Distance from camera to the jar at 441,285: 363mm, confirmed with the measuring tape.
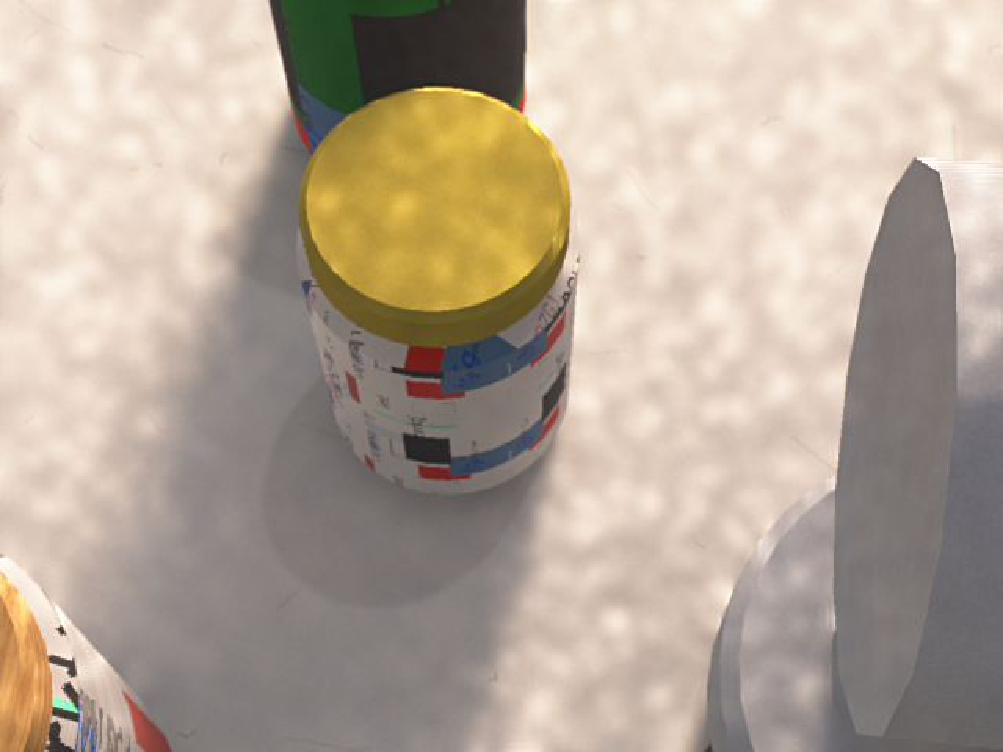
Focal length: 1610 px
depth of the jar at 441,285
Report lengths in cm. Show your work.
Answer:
Distance ≈ 36.3 cm (your figure)
So the depth is 36.3 cm.
